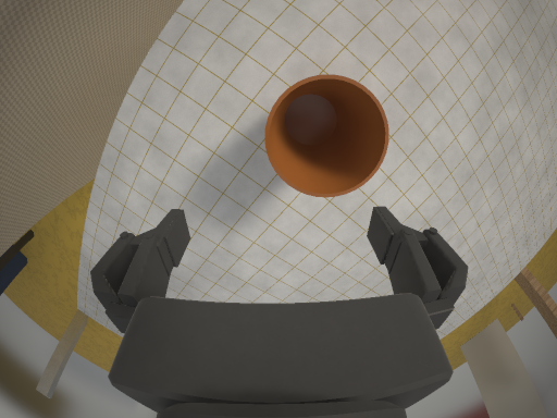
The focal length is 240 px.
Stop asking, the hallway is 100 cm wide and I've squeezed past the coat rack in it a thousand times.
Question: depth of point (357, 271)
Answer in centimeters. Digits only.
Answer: 35.7

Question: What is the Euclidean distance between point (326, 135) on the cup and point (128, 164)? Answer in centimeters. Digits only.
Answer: 25.4

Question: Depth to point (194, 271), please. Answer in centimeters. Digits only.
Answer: 35.6

